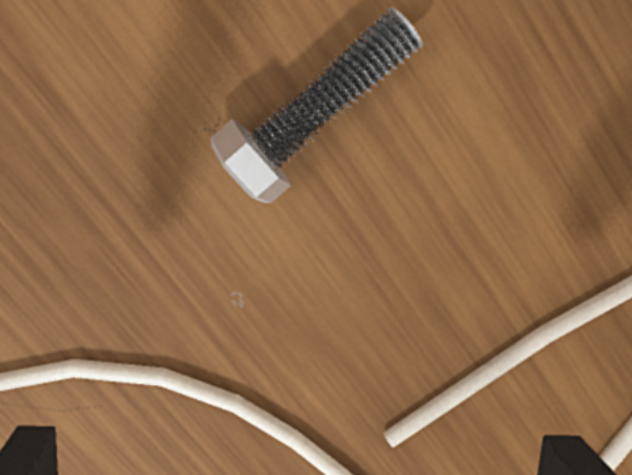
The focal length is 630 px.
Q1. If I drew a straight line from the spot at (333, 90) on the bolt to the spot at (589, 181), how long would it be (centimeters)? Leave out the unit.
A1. 6.2

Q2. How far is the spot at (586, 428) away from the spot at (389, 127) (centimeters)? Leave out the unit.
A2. 9

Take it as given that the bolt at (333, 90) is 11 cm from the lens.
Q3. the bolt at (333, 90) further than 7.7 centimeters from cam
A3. Yes

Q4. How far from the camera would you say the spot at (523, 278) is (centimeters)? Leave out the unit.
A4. 13.7

